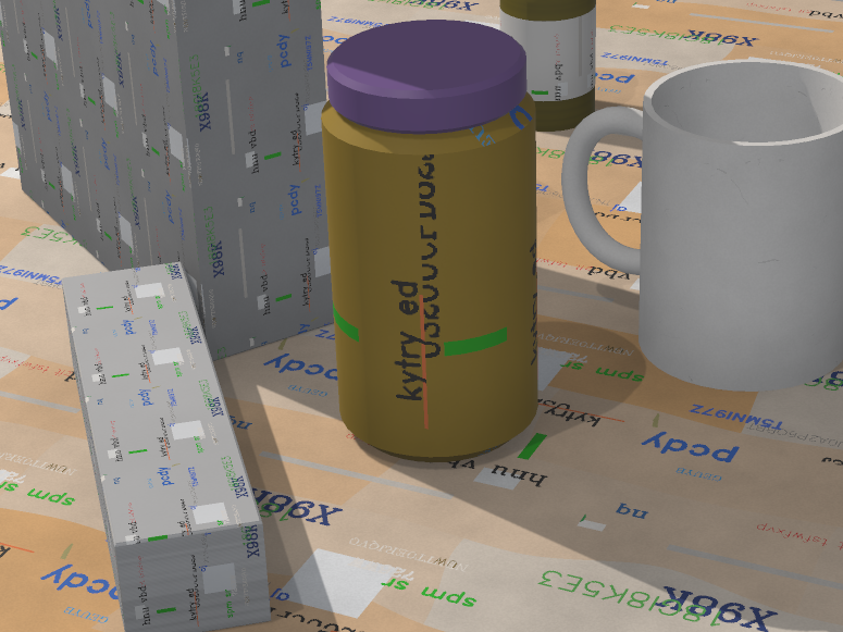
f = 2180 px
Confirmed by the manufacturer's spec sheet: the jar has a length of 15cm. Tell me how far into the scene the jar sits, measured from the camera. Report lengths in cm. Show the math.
Real size = 15.0 cm (given)
Endpoints: (427, 20), (431, 461)
Size in the image = √((431 - 427)² + (461 - 20)²) = 441 px
Depth = focal length × real size / size in the image = 2180 × 15.0 / 441 = 74.1 cm
